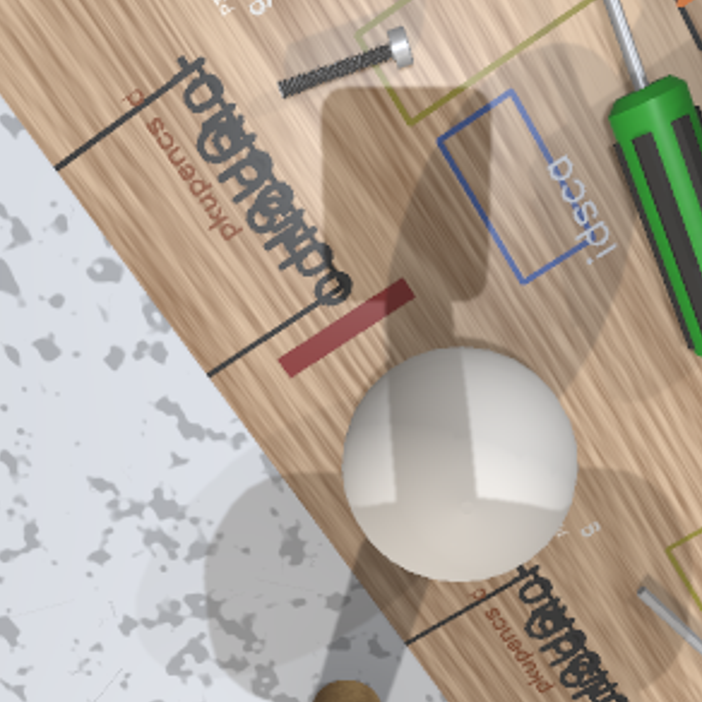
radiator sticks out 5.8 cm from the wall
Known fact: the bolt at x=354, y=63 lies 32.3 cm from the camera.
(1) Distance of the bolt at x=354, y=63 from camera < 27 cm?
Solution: no
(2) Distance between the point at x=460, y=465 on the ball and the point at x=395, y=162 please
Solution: 12.1 cm
